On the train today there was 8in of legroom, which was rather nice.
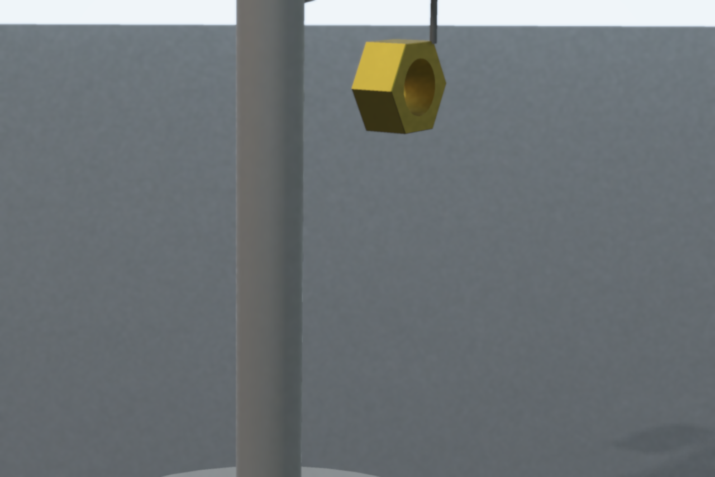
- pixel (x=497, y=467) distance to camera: 26in
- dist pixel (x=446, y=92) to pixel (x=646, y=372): 66in
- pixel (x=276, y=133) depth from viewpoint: 20in
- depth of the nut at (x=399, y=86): 23in
